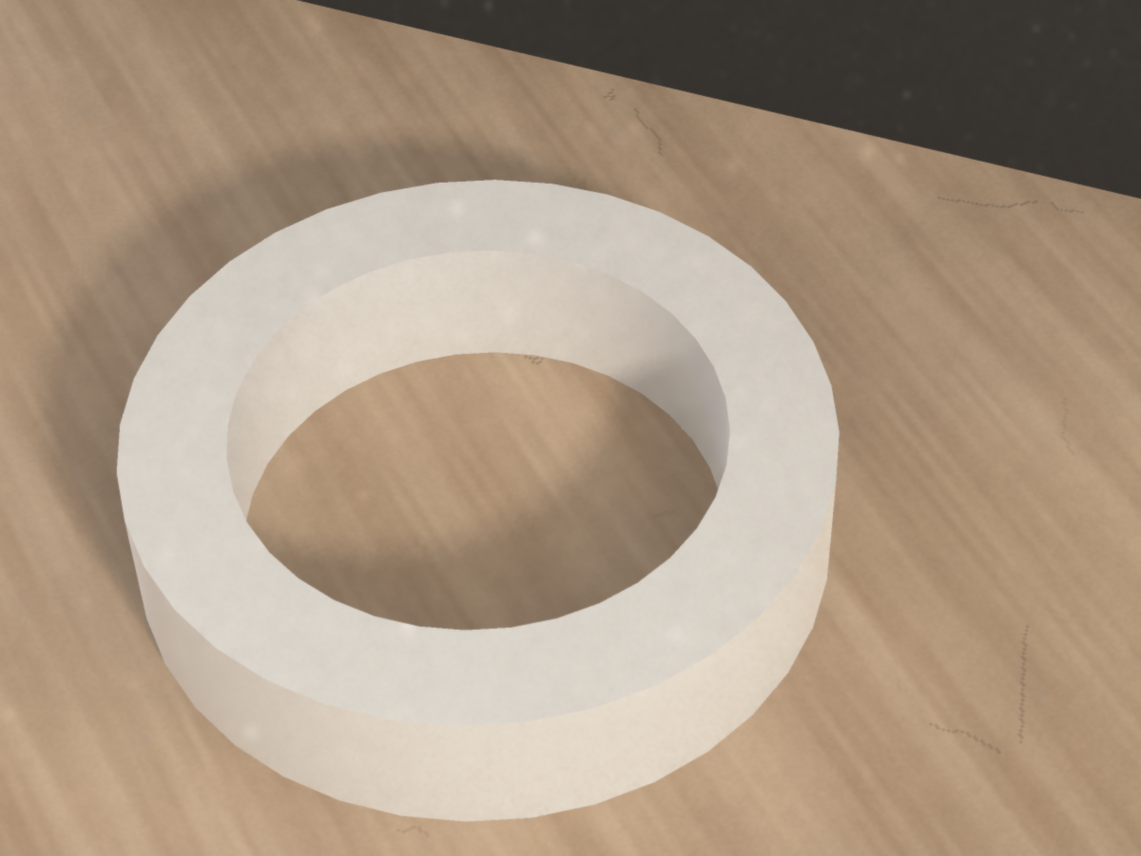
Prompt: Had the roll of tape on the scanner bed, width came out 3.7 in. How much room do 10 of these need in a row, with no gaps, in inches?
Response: 37

